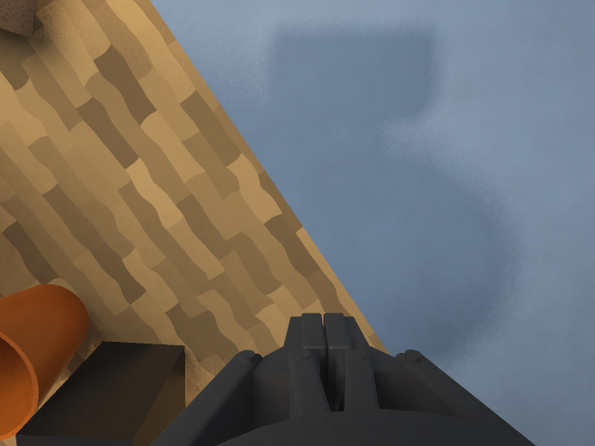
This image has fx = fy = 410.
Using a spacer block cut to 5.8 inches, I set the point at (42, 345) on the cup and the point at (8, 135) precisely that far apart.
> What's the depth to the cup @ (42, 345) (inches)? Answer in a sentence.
The cup @ (42, 345) has a depth from the camera of 9.9 inches.
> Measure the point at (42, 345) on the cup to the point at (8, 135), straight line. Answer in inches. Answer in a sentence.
Going straight from the point at (42, 345) on the cup to the point at (8, 135) covers 5.8 inches.
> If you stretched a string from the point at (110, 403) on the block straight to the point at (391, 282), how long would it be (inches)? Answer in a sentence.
In the real scene, the point at (110, 403) on the block and the point at (391, 282) are separated by 8 inches, point to point.
